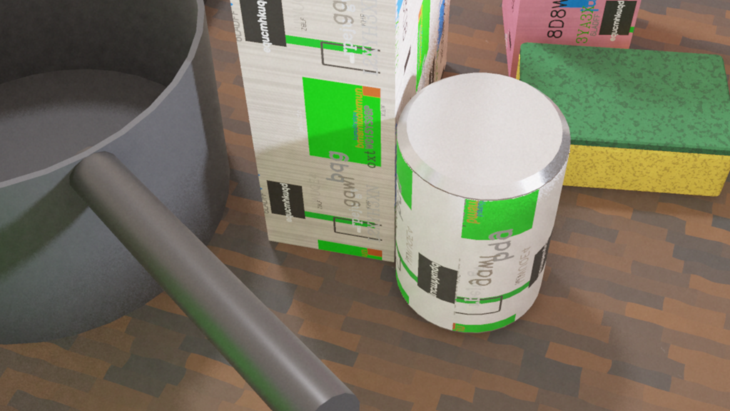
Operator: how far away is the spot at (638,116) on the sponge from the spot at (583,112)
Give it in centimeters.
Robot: 2.9
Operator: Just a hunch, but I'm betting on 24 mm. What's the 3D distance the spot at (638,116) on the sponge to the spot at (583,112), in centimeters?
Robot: 2.9
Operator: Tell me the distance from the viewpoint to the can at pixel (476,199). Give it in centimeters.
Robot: 38.5
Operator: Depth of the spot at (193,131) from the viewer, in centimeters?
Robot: 44.8
